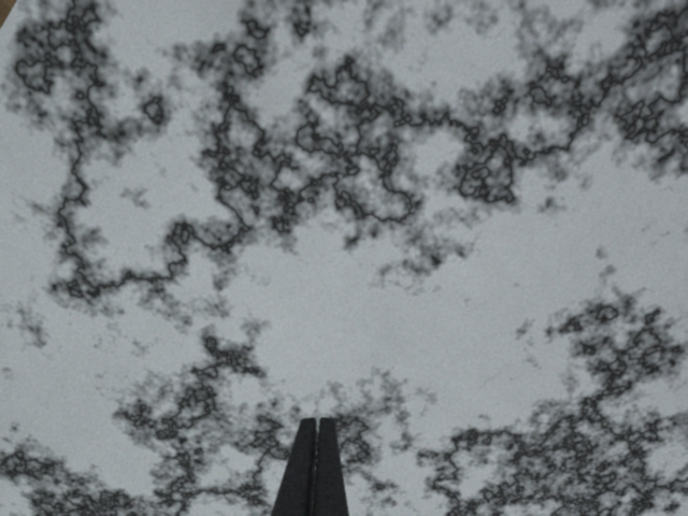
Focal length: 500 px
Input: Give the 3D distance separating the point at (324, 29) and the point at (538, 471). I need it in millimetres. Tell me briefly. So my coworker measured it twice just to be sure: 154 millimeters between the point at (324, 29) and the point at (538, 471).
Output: 154 millimeters, going by the figure you gave.
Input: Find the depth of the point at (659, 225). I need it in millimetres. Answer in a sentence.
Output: It's 135 millimeters away.
